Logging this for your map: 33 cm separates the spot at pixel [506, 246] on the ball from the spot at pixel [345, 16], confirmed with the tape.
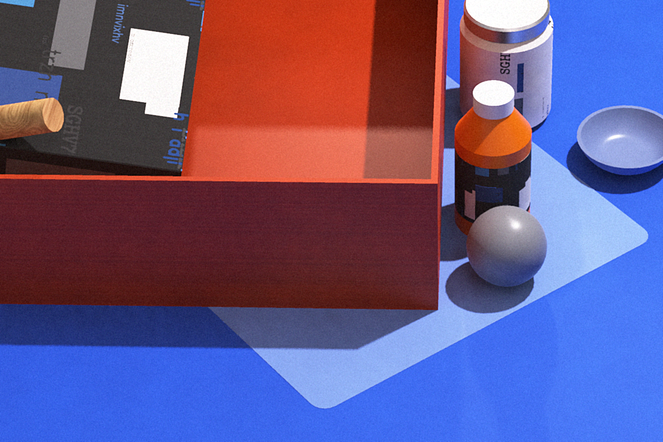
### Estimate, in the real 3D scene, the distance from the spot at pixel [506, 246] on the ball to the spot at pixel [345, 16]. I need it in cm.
33 cm

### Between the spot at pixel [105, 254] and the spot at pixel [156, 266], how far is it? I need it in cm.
approx. 3 cm

